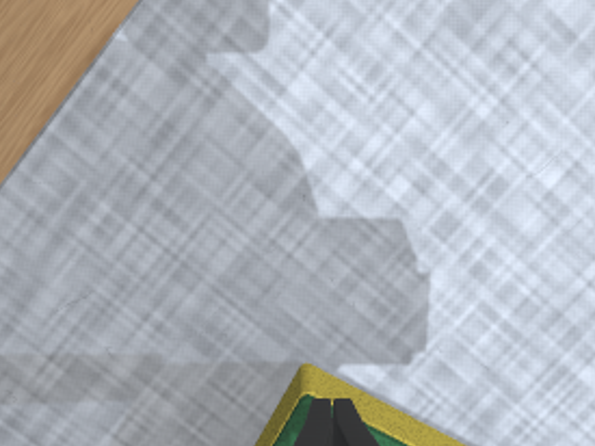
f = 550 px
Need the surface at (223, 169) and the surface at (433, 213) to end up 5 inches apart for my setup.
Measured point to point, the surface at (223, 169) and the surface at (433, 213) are 3 inches apart.
